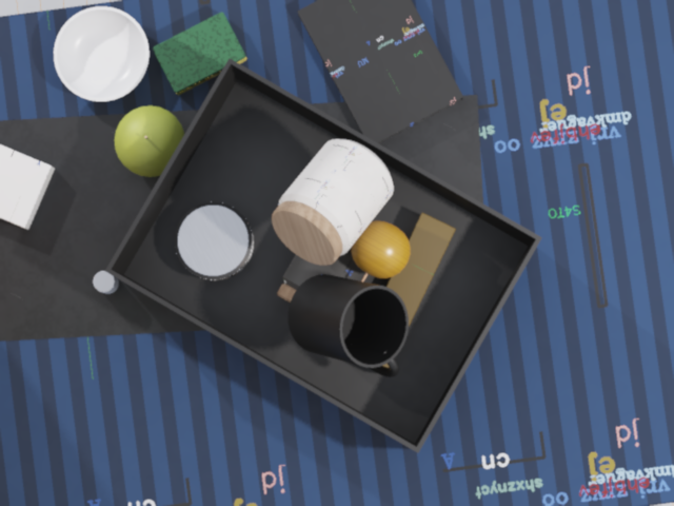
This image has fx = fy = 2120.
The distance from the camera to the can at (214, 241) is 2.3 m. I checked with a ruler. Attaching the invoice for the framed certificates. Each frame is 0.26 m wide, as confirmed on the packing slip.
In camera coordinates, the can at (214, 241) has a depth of 2.3 m.
